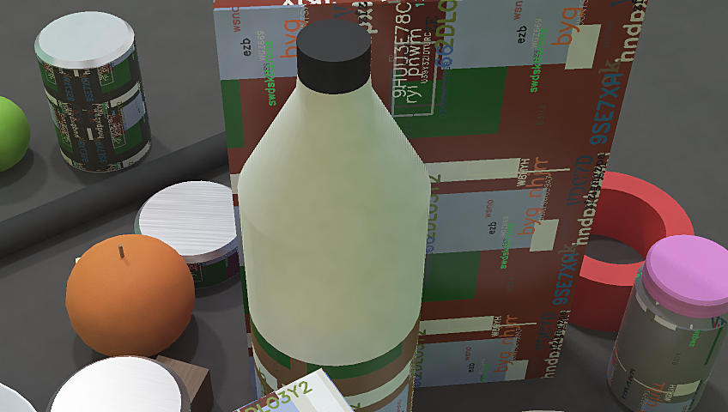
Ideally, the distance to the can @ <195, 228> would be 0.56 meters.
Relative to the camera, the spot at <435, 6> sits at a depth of 0.447 meters.
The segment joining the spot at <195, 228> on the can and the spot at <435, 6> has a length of 0.318 meters.
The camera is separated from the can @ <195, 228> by 0.704 meters.
